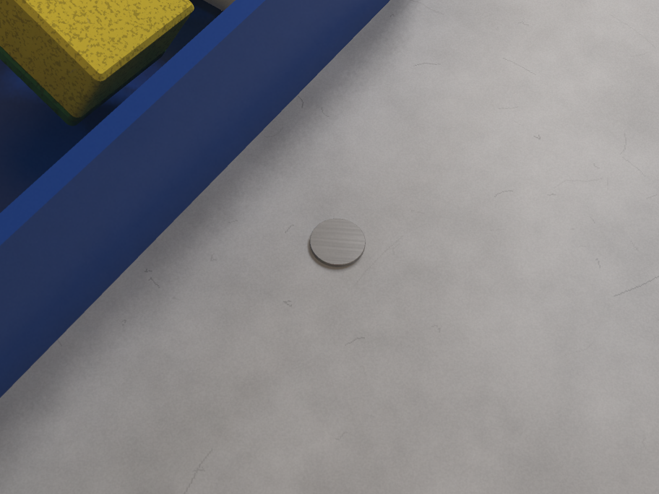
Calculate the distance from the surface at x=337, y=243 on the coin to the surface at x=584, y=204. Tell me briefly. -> approx 0.109 m
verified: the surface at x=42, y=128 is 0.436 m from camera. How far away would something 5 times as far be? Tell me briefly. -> That would be 2.18 m.
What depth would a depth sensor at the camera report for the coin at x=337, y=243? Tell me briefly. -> 0.411 m.
